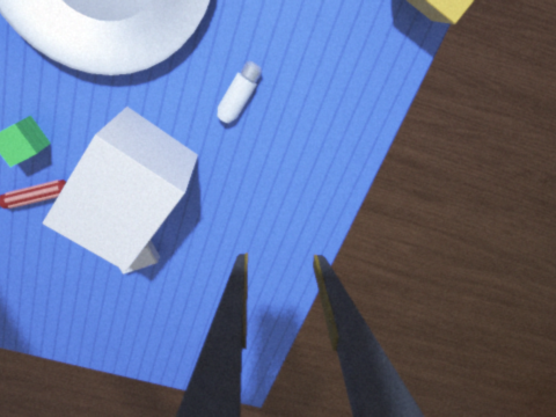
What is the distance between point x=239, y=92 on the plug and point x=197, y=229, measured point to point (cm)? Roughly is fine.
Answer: 15 cm
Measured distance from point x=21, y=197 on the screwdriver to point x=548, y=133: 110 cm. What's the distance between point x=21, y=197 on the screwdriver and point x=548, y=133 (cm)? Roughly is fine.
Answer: 110 cm
